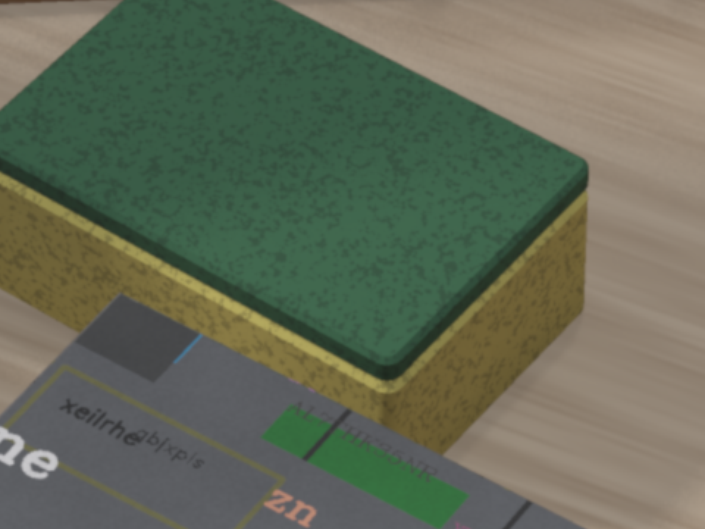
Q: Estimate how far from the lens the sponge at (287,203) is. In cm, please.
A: ~86.7 cm
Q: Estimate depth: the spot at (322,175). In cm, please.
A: ~87.1 cm
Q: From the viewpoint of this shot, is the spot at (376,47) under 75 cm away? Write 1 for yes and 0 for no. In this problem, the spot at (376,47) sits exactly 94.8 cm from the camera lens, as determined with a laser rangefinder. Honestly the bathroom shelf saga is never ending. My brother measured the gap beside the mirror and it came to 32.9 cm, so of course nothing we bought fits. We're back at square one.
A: 0
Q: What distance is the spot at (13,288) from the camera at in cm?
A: ~90 cm
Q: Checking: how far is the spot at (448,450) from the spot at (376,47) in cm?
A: ~10.2 cm
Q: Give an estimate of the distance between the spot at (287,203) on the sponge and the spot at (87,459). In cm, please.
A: ~10 cm
